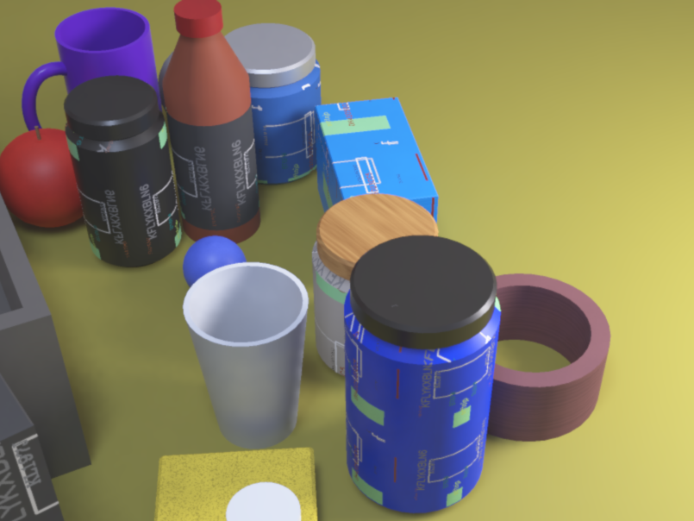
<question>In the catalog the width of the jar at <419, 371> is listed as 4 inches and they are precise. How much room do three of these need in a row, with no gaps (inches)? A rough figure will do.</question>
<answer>12</answer>
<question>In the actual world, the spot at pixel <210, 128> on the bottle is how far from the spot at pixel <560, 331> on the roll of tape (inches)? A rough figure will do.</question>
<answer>14</answer>
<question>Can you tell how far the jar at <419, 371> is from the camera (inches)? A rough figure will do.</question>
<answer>28</answer>
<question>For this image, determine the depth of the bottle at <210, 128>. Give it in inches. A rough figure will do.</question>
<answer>37</answer>
